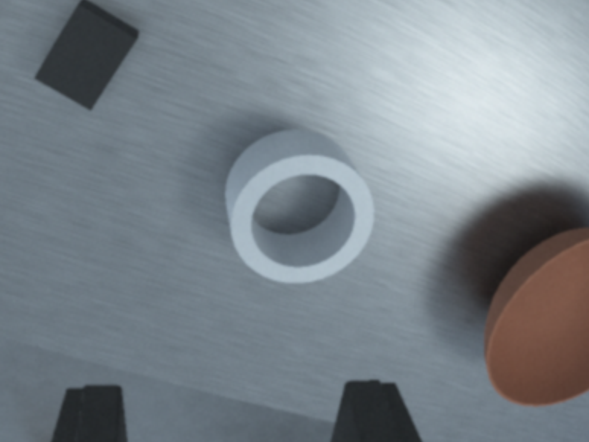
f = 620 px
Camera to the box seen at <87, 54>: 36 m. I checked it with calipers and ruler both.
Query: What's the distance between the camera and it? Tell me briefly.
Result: 36 m can't be right. It looks like about 0.381 m.
